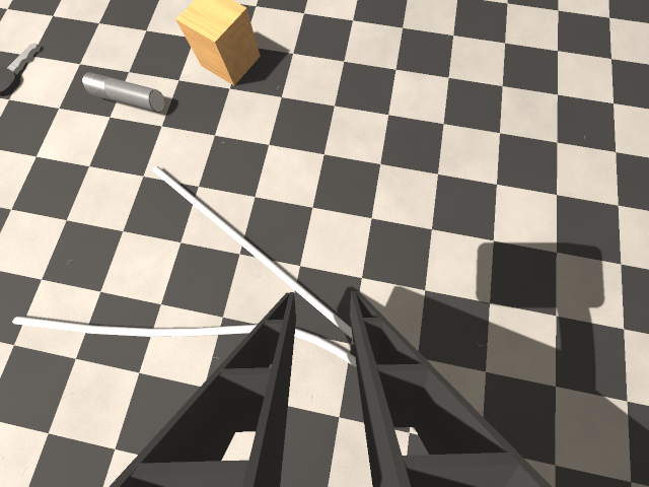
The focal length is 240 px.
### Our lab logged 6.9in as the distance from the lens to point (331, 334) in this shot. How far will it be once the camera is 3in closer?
3.9in.

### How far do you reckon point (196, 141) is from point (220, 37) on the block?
3.1in.

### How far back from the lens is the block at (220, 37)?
7.1in.

